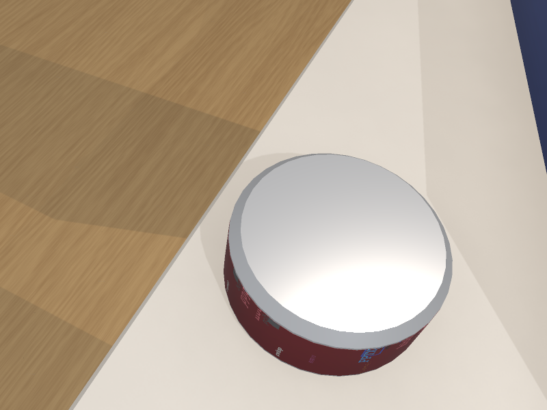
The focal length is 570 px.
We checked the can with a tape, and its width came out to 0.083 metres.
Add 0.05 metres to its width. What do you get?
0.133 metres
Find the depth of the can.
0.204 metres
